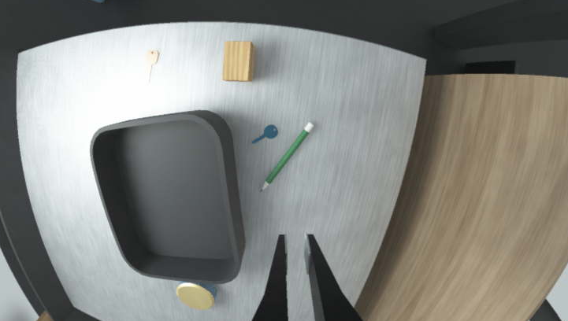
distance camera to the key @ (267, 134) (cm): 35.8
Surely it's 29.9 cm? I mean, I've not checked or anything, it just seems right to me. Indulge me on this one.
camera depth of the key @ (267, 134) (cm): 35.8
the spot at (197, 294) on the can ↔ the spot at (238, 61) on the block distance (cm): 43.7
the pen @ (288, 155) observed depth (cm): 36
